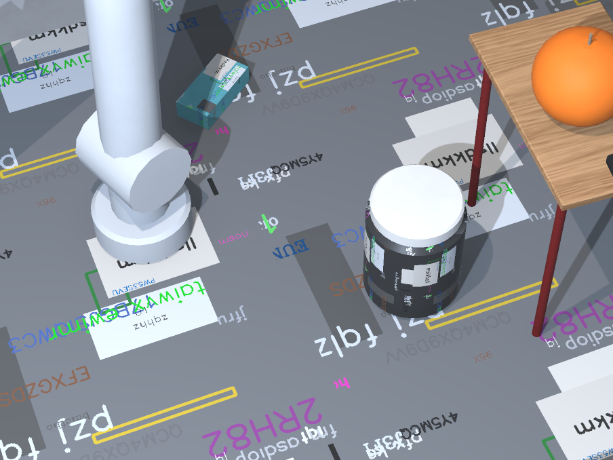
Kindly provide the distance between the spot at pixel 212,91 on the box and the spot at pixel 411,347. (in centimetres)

32.6 cm.

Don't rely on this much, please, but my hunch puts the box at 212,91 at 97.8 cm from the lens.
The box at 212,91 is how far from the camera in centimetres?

144.8 cm.

